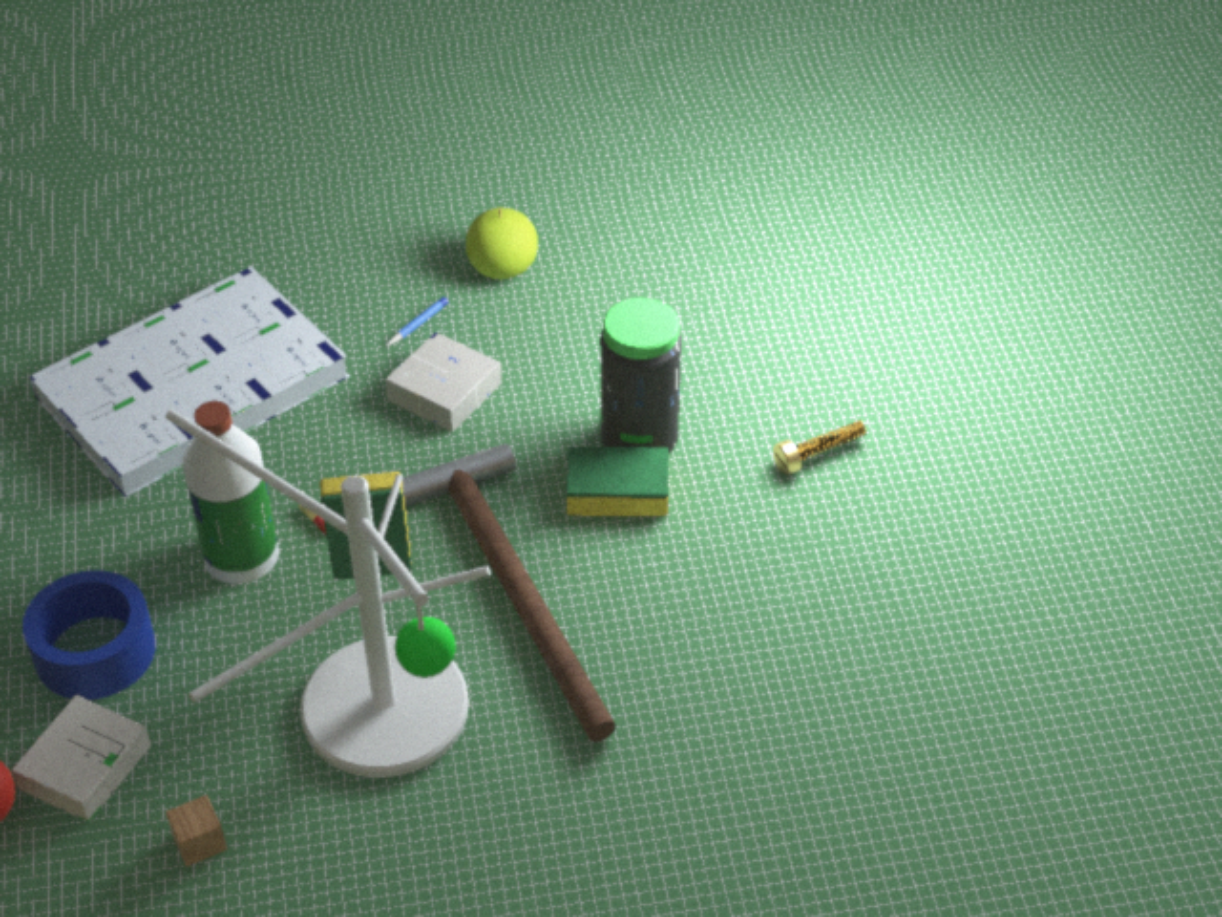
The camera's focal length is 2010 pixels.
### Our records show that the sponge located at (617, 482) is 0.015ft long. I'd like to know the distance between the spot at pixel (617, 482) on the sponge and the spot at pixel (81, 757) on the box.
~1.7ft.

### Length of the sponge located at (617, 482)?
0.015ft can't be right. It looks like about 0.3ft.

